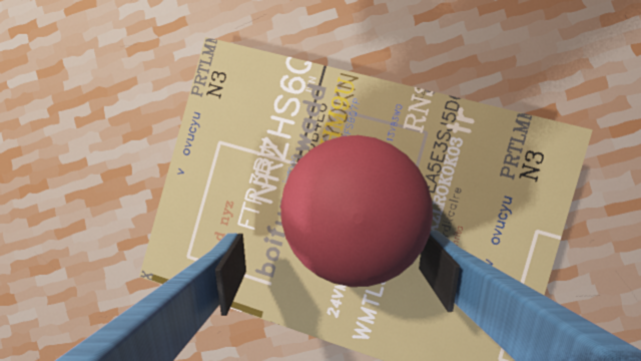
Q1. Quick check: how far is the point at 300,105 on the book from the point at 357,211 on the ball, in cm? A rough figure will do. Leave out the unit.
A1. 9

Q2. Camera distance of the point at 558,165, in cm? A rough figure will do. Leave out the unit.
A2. 14

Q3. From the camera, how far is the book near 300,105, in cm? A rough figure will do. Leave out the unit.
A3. 15

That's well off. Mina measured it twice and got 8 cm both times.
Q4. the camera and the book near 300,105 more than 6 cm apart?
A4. Yes

